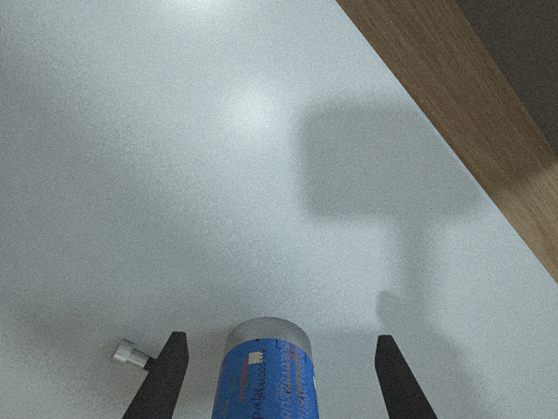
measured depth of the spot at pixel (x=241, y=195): 5.9 inches
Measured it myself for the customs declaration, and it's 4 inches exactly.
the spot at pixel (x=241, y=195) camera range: 4 inches
